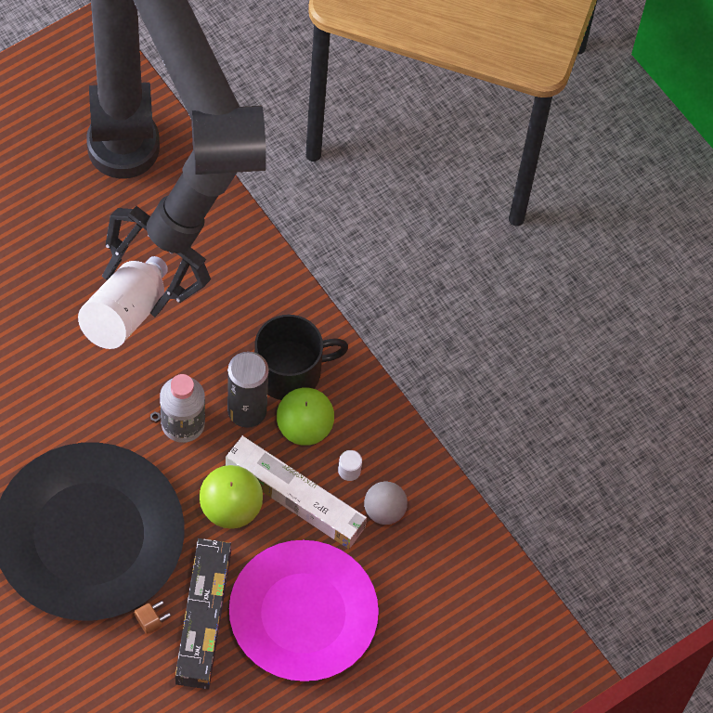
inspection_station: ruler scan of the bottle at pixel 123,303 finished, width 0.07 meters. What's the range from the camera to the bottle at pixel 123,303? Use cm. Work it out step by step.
Actual size = 7.0 cm (as stated)
Edges: (106, 281), (145, 318)
Size in pixels = √((145 - 106)² + (318 - 281)²) = 54 px
Focal length ≈ 2530 px
Distance = focal length · actual size / size in pixels = 2530 · 7.0 / 54 = 328.0 cm
